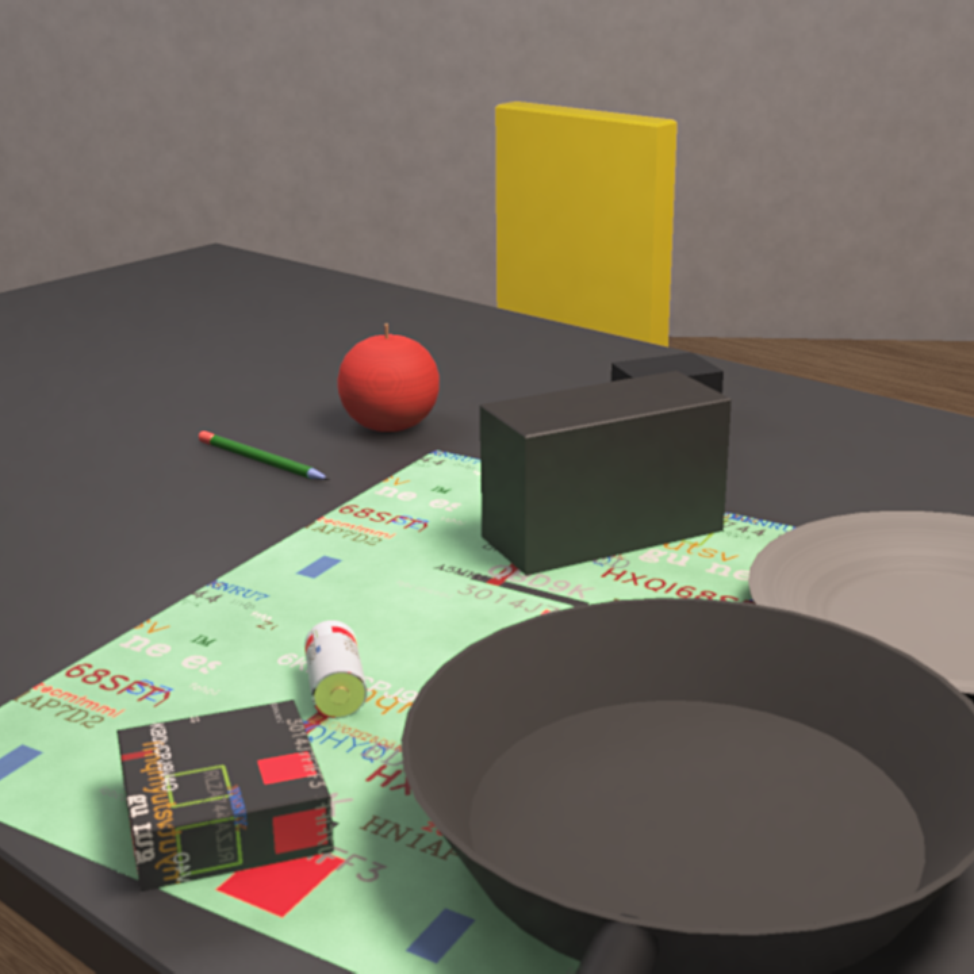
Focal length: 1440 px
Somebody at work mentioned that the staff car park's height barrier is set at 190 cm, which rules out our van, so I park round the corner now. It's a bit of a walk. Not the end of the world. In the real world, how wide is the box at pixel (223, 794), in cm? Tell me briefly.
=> Somewhere near 7.7 cm.
